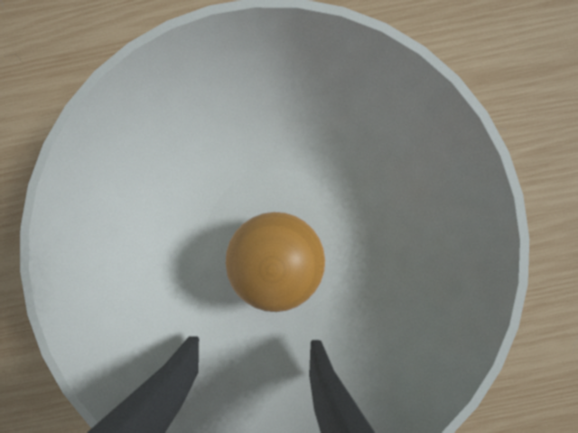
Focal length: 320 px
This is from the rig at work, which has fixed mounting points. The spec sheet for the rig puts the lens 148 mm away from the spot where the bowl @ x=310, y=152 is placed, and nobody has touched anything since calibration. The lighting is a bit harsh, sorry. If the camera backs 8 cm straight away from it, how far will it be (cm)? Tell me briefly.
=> That would be 22.8 cm.
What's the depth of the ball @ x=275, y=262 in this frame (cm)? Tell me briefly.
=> It's 11 cm away.
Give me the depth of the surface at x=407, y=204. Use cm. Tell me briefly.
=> The camera is 13.9 cm from the surface at x=407, y=204.
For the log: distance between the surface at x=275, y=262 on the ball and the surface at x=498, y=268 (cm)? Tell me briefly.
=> It comes to 7.8 cm.
